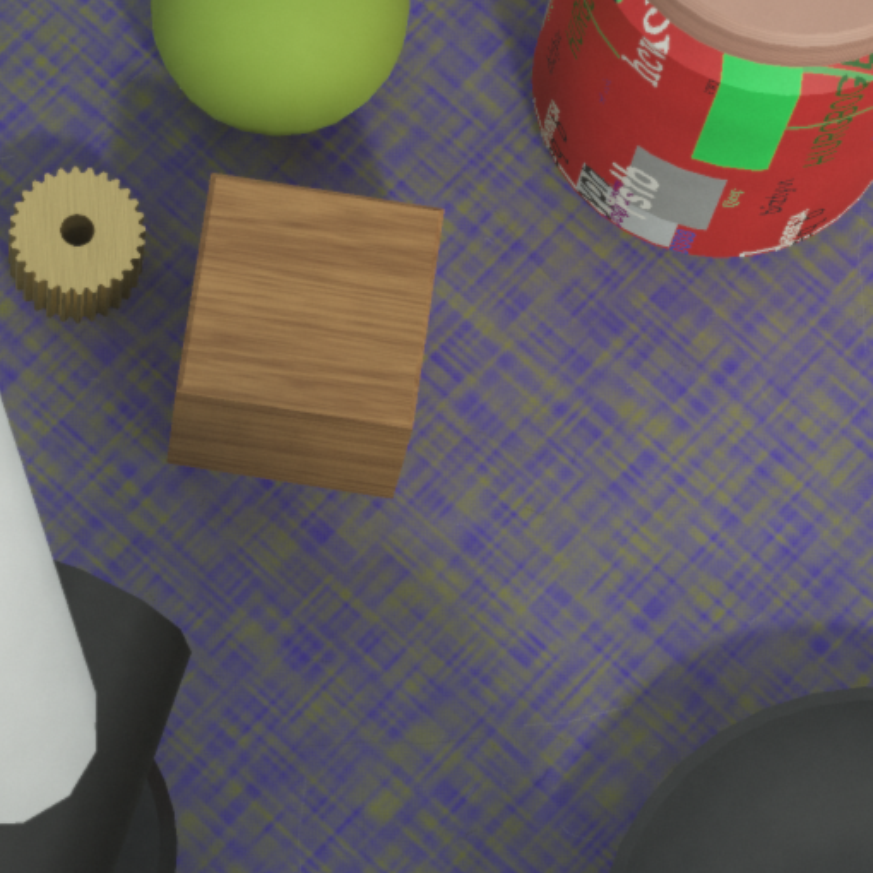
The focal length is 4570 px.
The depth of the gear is 1067 millimeters.
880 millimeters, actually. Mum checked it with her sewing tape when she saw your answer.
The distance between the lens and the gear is 880 millimeters.
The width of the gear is 26 millimeters.
